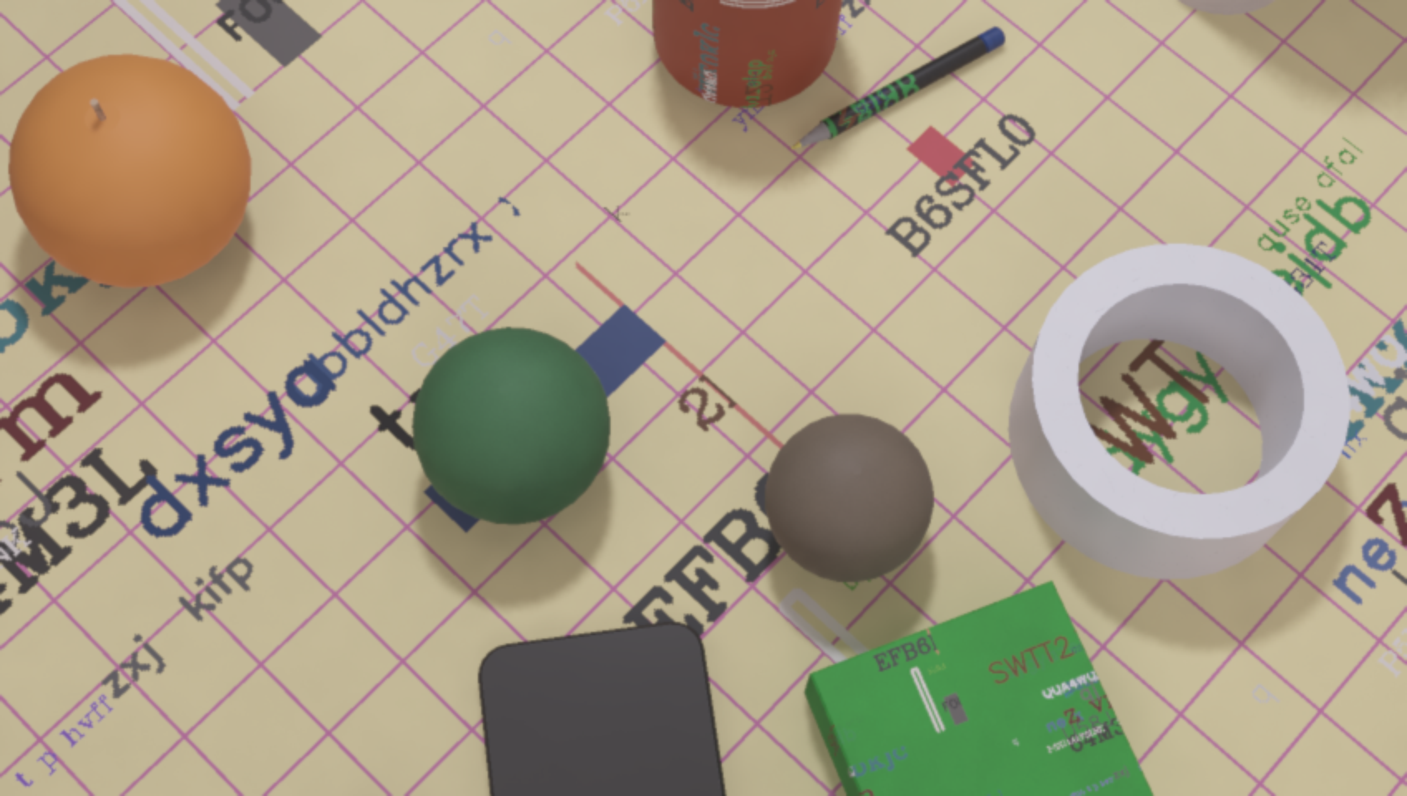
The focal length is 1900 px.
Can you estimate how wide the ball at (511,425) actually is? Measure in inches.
2.6 inches
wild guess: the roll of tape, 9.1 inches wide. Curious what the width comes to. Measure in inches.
4.5 inches
